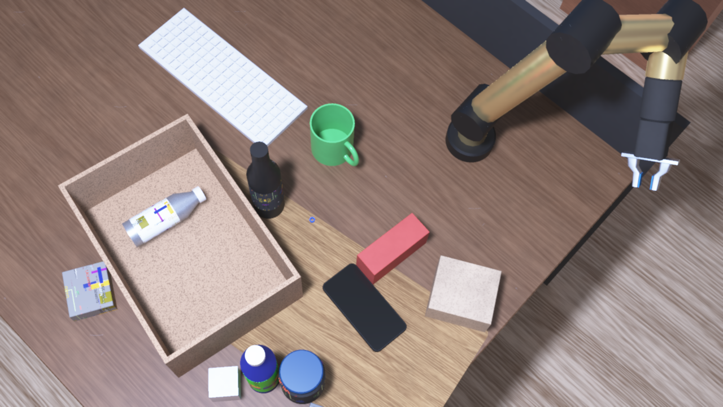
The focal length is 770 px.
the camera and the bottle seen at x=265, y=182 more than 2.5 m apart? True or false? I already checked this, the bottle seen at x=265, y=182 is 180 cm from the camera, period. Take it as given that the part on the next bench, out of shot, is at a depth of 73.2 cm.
false
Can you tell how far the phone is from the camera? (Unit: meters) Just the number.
1.89
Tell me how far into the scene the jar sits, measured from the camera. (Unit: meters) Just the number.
1.7
